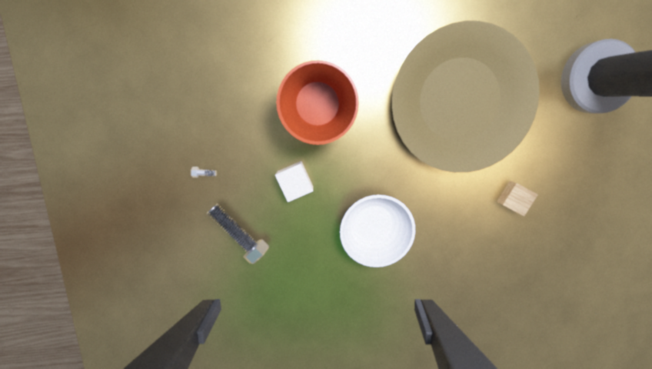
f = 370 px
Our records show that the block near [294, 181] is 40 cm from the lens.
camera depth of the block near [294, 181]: 40 cm.
